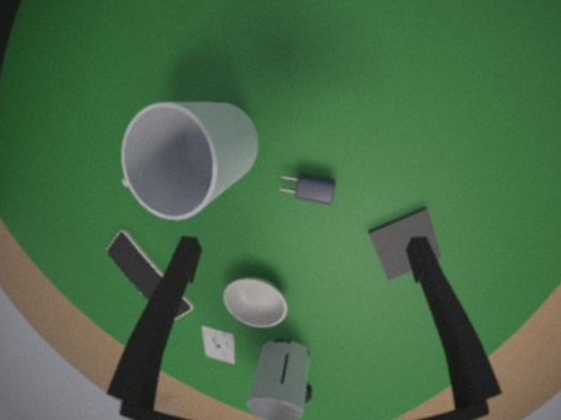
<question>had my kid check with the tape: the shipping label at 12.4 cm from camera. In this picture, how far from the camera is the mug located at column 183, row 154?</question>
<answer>about 27.2 cm</answer>
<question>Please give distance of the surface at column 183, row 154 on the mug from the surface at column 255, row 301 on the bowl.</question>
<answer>about 20.5 cm</answer>
